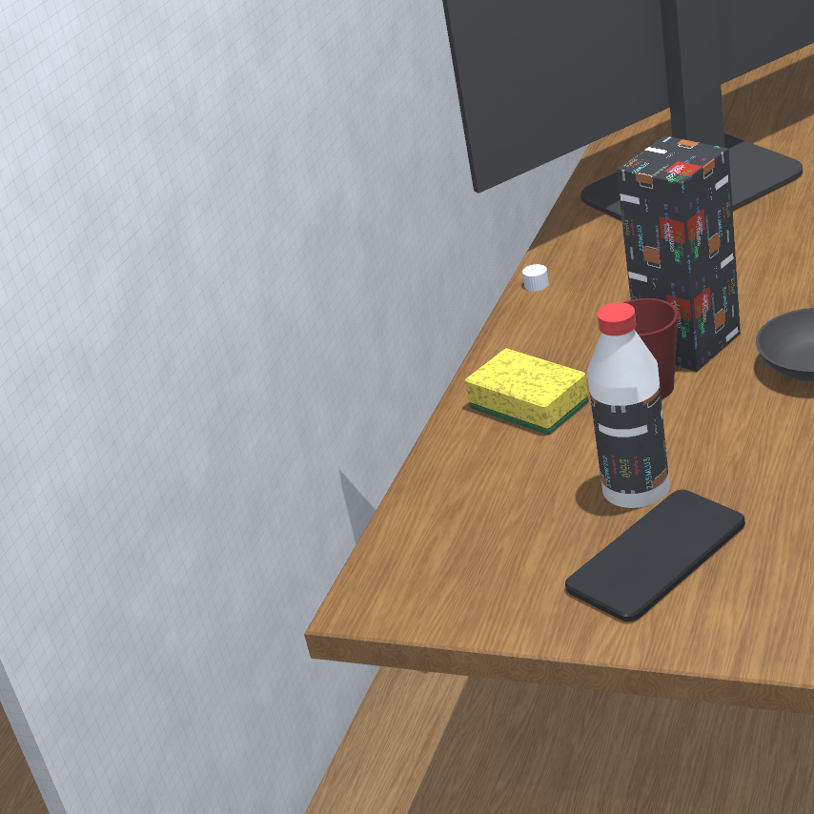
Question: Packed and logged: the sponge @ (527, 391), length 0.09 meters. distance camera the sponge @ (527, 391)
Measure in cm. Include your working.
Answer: Real size = 9.0 cm (given)
Endpoints: (473, 372), (580, 408)
Size in the image = sqrt((580 - 473)^2 + (408 - 372)^2) = 113 px
Focal length: about 1560 px
Distance from the camera = focal length * real size / size in the image = 1560 * 9.0 / 113 = 124.2 cm
